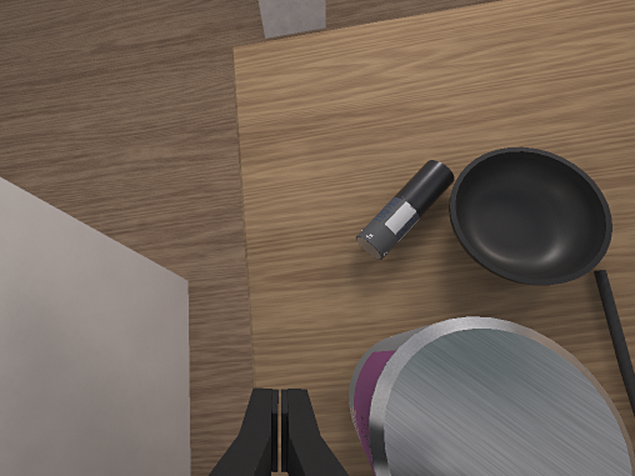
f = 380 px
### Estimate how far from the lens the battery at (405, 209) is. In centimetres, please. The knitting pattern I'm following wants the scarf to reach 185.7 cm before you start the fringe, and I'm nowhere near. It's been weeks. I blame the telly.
23.6 cm

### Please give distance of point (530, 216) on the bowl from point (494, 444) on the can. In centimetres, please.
17.1 cm

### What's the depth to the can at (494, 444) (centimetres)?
12 cm

